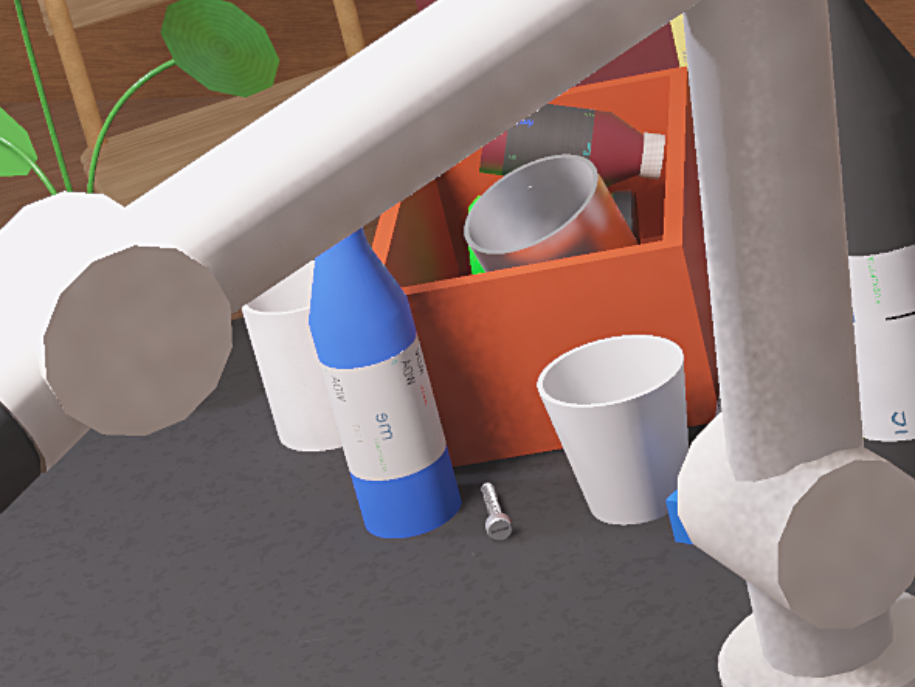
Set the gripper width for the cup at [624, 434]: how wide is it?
0.07 meters

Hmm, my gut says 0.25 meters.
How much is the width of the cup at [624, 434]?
0.07 meters

